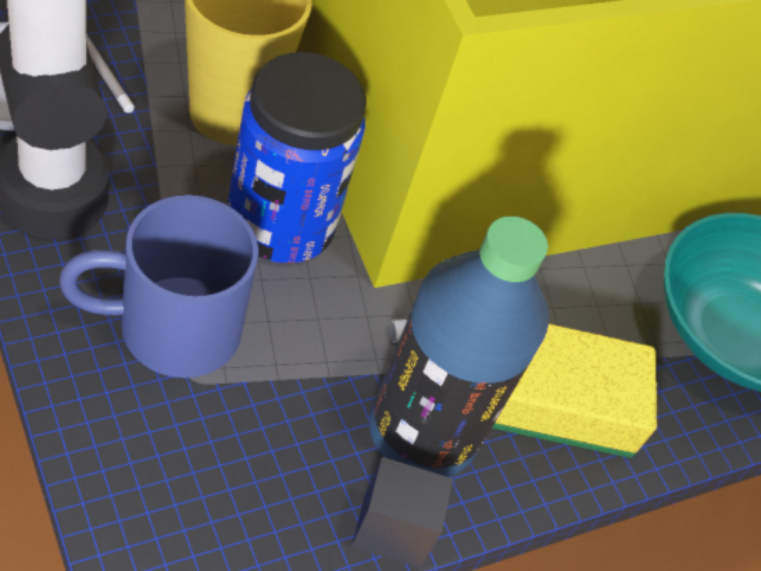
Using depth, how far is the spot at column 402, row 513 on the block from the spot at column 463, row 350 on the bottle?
10 cm
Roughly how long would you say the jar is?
13.4 cm
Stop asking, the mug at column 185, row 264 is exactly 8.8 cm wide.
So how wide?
8.8 cm
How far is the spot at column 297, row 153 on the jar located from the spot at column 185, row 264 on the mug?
10.7 cm
